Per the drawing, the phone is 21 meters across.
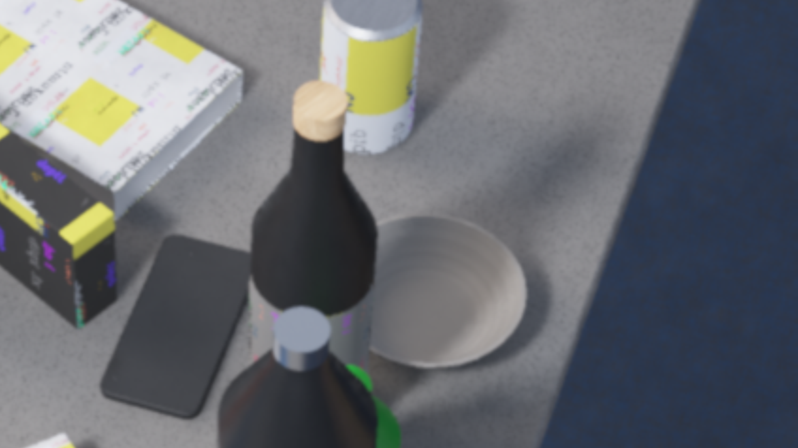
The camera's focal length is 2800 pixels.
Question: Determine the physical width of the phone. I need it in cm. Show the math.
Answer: 21 meters can't be right, so I'll go by the picture.
Depth ≈ 185.4 cm
Opposite edges: (135, 307), (227, 346)
Size in pixels = √((227 - 135)² + (346 - 307)²) = 100 px
Actual size = depth · size in pixels / focal length = 185.4 · 100 / 2800 = 6.6 cm
